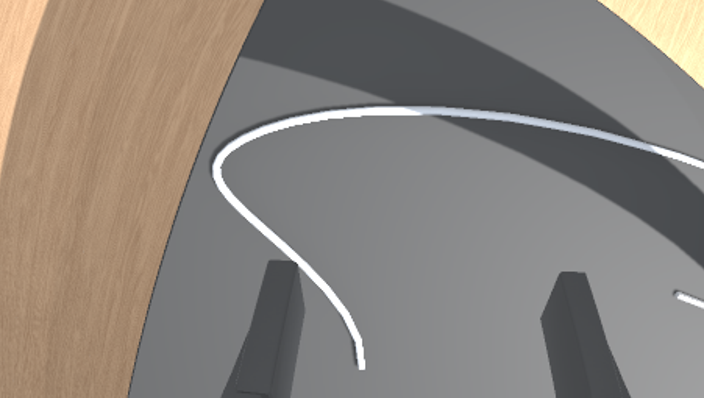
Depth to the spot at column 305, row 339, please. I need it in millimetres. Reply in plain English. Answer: Estimated at 370 millimetres.
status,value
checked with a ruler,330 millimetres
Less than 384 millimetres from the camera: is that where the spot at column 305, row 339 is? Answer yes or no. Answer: Yes
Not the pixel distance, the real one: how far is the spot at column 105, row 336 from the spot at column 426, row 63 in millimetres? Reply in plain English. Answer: Straight line: 965 millimetres.
